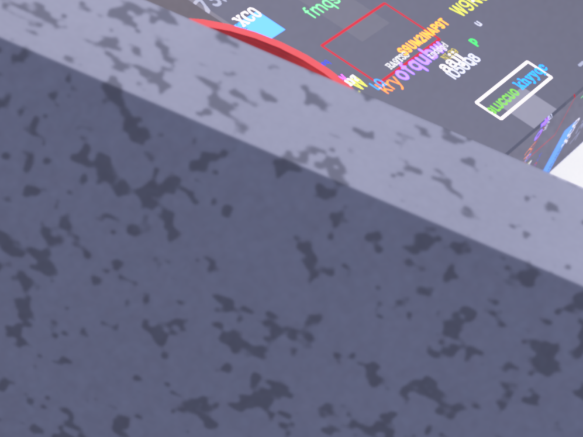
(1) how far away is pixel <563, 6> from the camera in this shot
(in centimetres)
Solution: approx. 79.9 cm
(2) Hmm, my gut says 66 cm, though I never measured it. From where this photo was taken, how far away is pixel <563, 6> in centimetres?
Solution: approx. 79.9 cm
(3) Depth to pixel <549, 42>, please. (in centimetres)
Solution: approx. 77.7 cm
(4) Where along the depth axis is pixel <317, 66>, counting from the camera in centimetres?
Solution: approx. 59.6 cm
